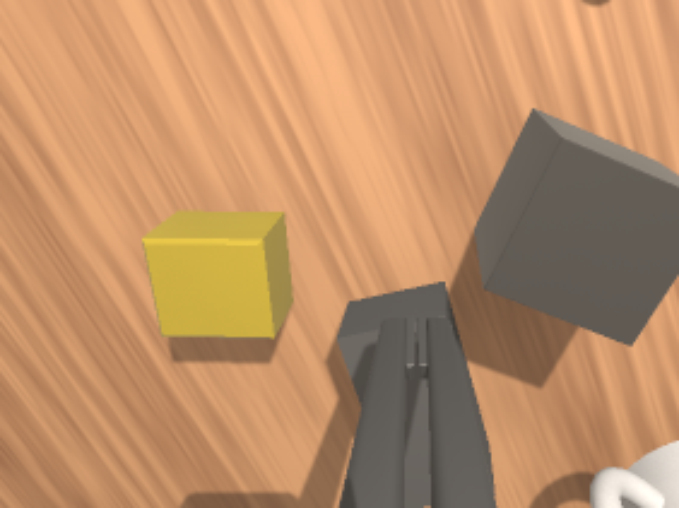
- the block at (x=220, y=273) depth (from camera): 0.178 meters
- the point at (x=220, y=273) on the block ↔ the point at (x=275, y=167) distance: 0.04 meters
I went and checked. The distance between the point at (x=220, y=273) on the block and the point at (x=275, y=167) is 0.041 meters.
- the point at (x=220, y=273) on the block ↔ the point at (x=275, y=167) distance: 0.041 meters
